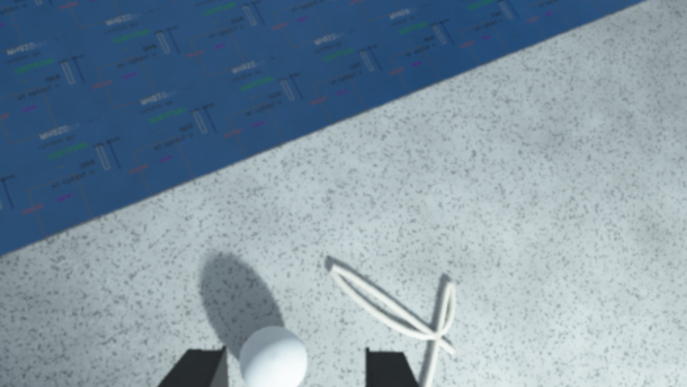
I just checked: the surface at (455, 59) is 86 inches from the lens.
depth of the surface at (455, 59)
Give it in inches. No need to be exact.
86
